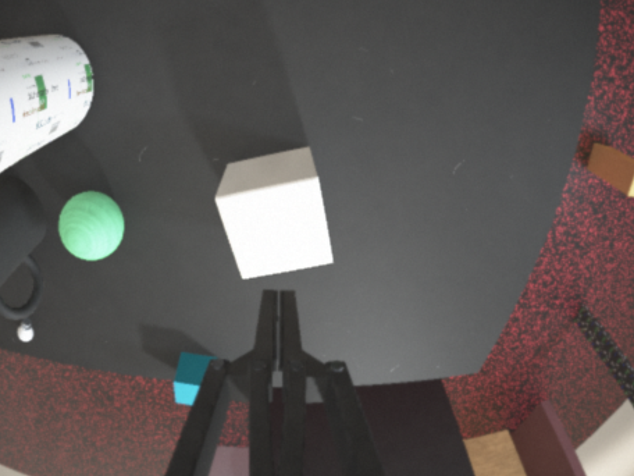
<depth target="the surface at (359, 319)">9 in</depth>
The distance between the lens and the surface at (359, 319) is 9 in.
